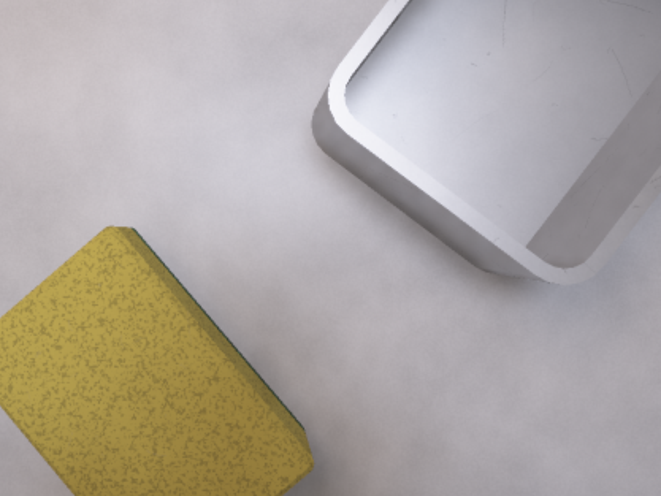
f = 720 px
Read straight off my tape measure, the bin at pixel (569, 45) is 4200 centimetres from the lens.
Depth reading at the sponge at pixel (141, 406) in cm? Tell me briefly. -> The camera is 21.6 centimetres from the sponge at pixel (141, 406).
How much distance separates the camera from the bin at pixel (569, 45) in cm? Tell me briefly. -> It looks closer to 26.6 centimetres, so I'd double-check that 4200 centimetres.
